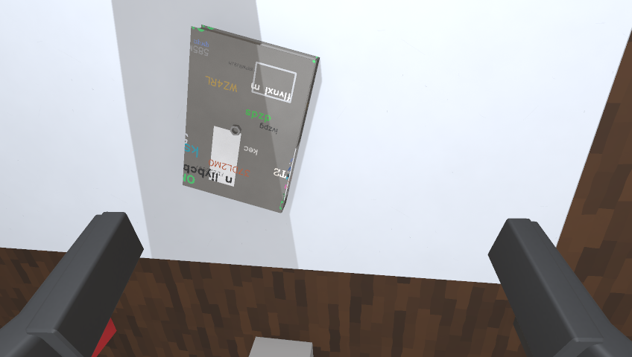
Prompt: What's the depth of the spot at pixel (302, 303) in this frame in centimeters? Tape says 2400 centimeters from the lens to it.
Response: Roughly 180.8 centimeters. The 2400 centimeters figure must have the wrong number or unit.

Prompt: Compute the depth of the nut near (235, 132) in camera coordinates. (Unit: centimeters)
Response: 35.1 centimeters

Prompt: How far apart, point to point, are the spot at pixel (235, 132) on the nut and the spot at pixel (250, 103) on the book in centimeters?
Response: 3.6 centimeters

